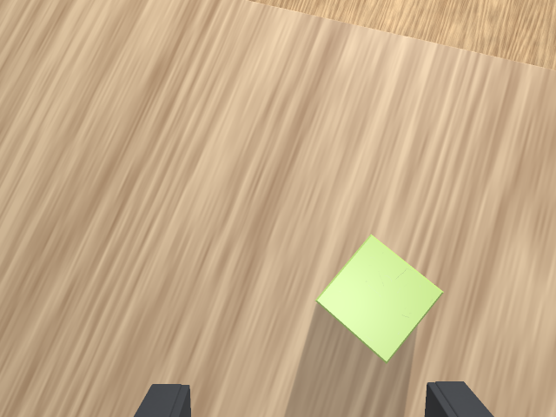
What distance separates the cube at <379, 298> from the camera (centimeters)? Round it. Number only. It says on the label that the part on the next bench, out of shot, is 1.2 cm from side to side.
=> 18
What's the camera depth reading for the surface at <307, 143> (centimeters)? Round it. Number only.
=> 24
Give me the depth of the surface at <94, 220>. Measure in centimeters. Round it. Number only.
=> 25
